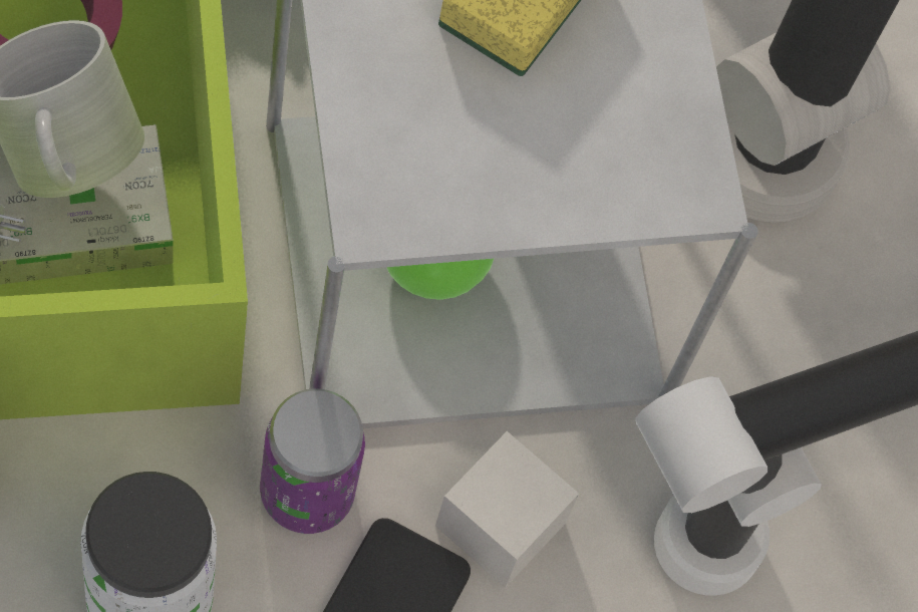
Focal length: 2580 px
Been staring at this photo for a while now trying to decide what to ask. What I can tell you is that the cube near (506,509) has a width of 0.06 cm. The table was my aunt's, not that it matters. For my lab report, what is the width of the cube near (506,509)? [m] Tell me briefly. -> That 0.06 cm doesn't fit this picture. I'd estimate 0.06 m.
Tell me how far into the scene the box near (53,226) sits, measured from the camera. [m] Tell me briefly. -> It's about 1.69 m away.
